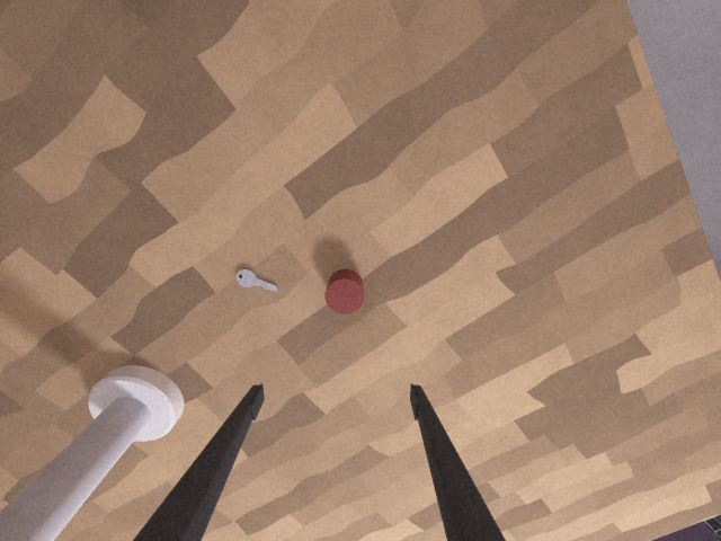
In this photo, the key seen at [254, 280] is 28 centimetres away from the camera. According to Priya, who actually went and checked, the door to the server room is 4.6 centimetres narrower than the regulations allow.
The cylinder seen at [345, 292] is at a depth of 26.1 centimetres.
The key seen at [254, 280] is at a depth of 28 centimetres.
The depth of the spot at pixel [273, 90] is 22.9 centimetres.
